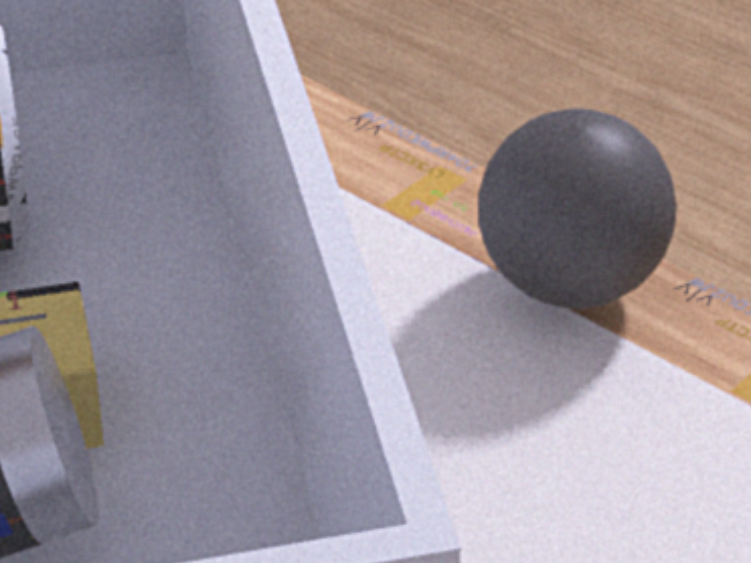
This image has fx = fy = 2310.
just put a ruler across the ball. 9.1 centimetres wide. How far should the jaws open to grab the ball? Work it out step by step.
True span ≈ 9.1 cm (your figure)
No estimate is needed, so the answer is 9.1 cm.
